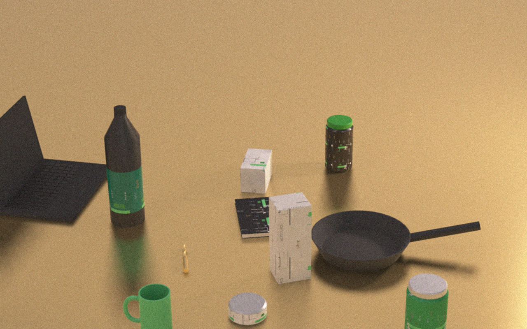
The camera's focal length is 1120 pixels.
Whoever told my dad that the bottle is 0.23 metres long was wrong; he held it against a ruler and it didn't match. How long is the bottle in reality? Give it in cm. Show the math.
Distance ≈ 277.5 cm
Opposite edges: (119, 105), (129, 227)
Size in the image = √((129 - 119)² + (227 - 105)²) = 122 px
Physical size = distance · size in the image / focal length = 277.5 · 122 / 1120 = 30.2 cm
